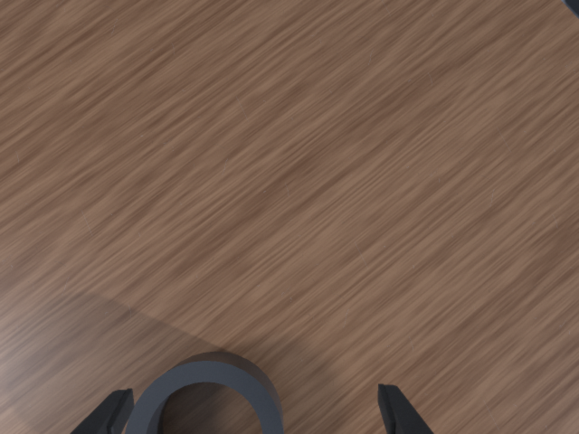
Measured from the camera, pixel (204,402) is 353 mm away.
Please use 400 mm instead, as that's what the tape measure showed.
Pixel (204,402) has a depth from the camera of 400 mm.
